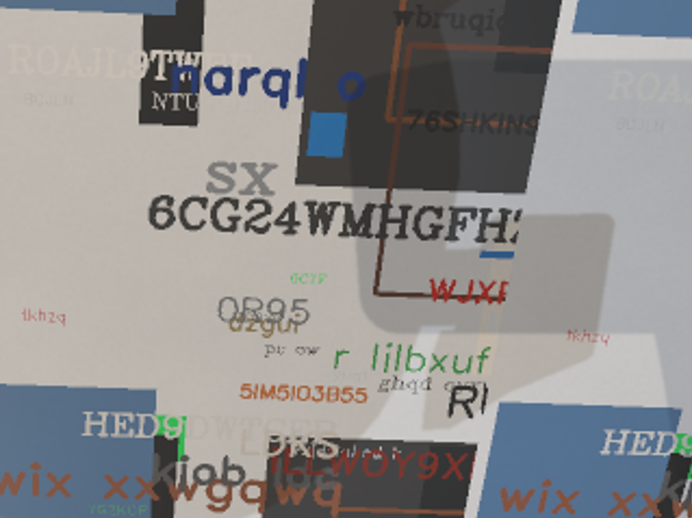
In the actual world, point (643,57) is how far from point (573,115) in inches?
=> Estimated: 0.5 inches.
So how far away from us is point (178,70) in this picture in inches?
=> About 5.7 inches.
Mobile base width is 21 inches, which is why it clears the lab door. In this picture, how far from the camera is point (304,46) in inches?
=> Roughly 5.8 inches.
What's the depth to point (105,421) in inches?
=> 6.4 inches or so.
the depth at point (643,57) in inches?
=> 6.2 inches or so.
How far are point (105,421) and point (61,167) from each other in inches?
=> About 1.8 inches.
